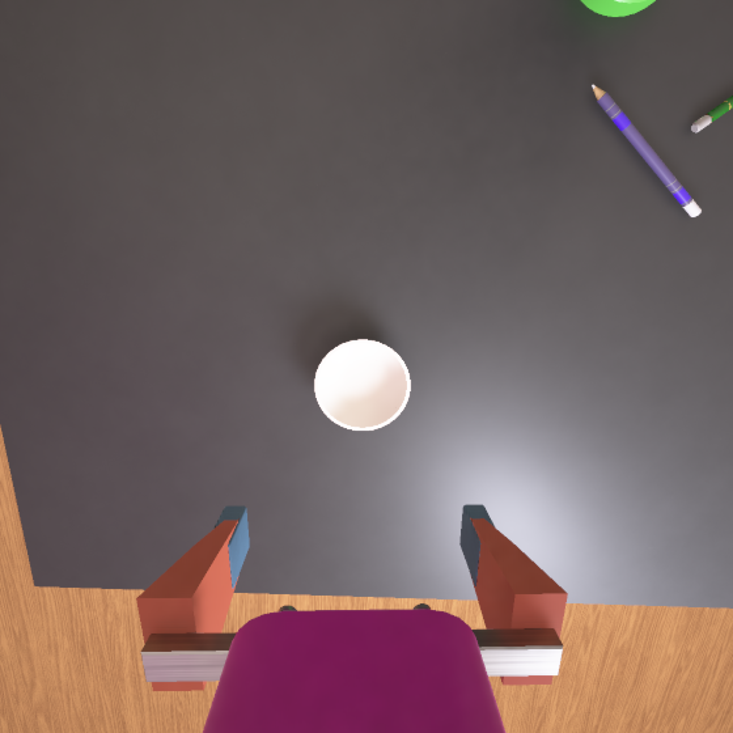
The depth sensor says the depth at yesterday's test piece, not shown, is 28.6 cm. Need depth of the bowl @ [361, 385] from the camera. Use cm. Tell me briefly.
Approximately 37.3 cm.
